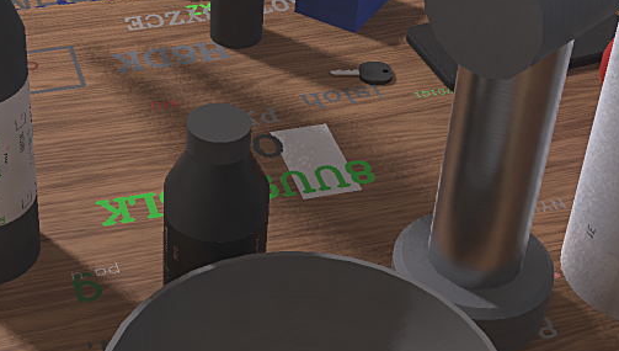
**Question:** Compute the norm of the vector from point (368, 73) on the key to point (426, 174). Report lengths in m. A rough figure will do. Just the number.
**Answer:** 0.1

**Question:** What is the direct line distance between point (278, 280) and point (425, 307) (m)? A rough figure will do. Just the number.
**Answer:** 0.07

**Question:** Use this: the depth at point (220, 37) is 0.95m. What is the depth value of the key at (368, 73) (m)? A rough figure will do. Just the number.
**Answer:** 0.93

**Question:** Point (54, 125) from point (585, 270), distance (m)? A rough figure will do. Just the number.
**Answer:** 0.34

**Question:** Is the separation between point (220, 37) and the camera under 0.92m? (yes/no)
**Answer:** No.

